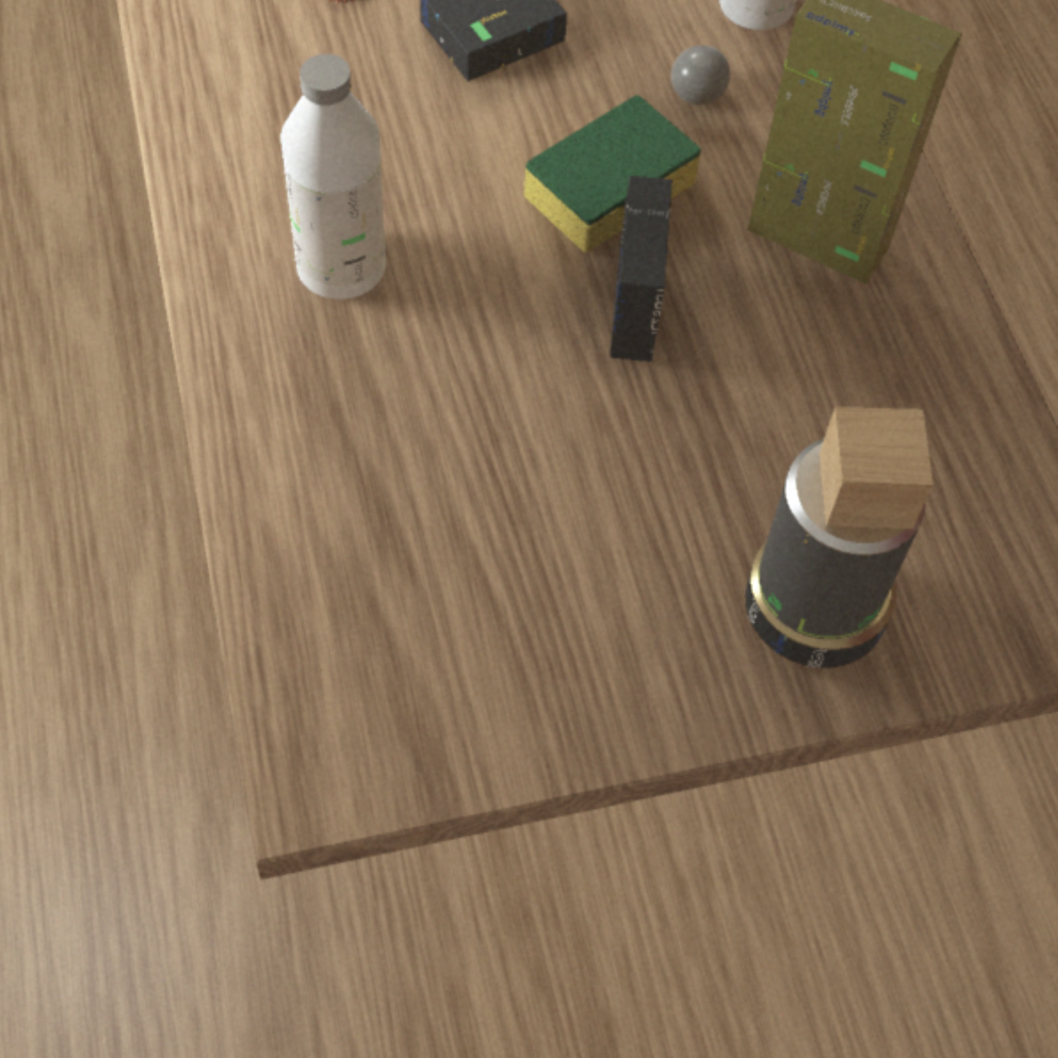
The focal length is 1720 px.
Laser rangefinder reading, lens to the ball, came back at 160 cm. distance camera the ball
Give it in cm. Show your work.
Distance from the camera = 160.0 cm (as stated)
No estimate is needed, so the answer is 160.0 cm.
